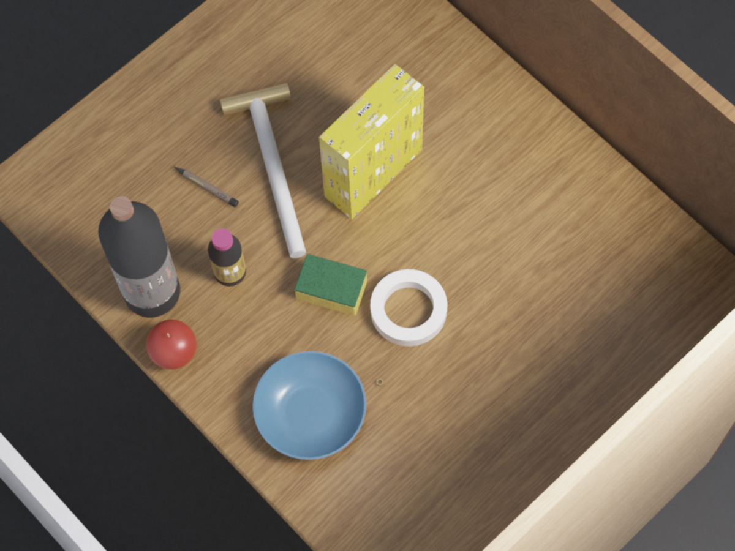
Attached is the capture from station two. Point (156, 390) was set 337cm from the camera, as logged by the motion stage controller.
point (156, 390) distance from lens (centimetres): 337
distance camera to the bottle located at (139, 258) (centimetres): 232
